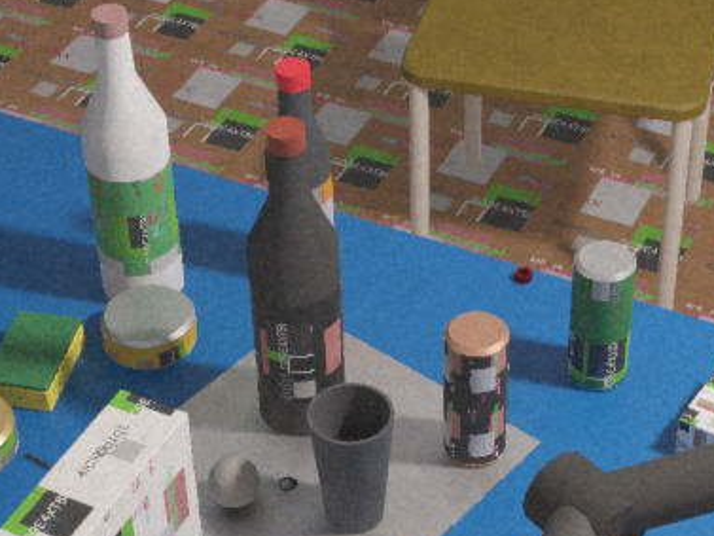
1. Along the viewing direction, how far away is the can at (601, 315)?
Approx. 159 cm.
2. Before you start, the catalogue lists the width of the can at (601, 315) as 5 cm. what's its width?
5 cm.
